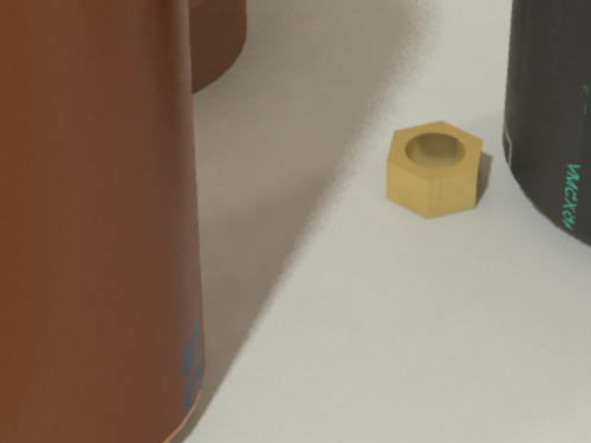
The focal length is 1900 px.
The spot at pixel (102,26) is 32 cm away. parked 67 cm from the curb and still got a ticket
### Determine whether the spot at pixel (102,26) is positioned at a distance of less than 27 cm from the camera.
nope

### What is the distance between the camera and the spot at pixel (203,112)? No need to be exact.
~49 cm

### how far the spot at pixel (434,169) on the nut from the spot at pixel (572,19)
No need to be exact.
~6 cm

